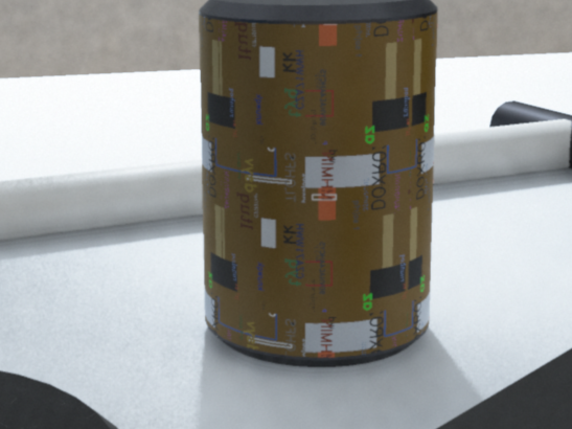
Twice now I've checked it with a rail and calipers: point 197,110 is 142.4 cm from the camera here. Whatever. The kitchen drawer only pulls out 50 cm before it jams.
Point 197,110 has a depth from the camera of 142.4 cm.
